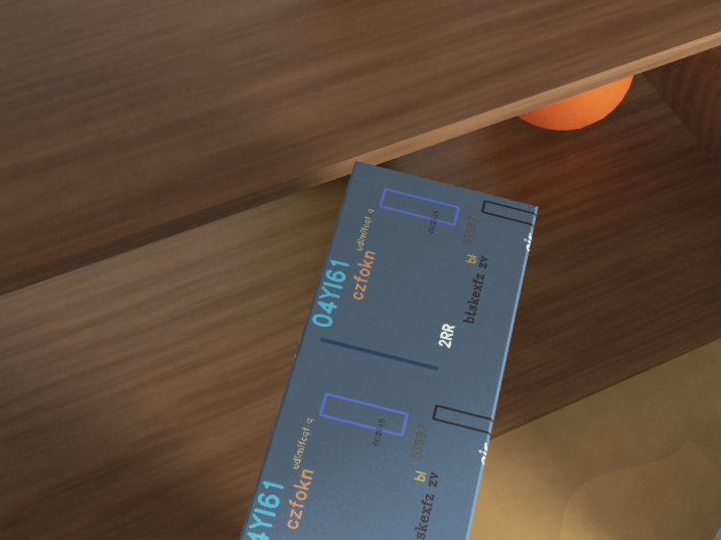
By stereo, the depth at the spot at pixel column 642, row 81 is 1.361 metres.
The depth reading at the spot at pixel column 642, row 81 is 1.361 metres.
